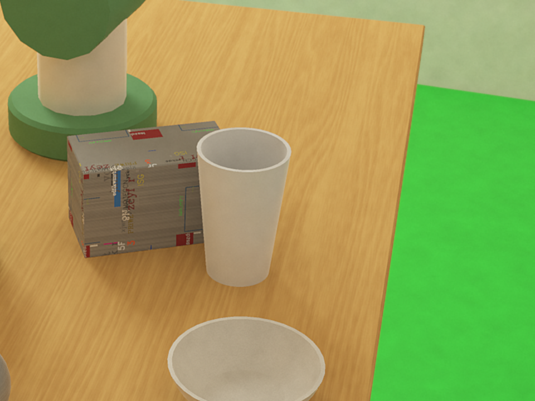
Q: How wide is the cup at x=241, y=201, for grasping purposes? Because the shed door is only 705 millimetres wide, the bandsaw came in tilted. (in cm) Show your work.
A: Depth ≈ 107.9 cm
Endpoints: (201, 199), (279, 214)
Span in pixels = √((279 - 201)² + (214 - 199)²) = 79 px
Focal length ≈ 1390 px
Physical span = depth · span in pixels / focal length = 107.9 · 79 / 1390 = 6.1 cm
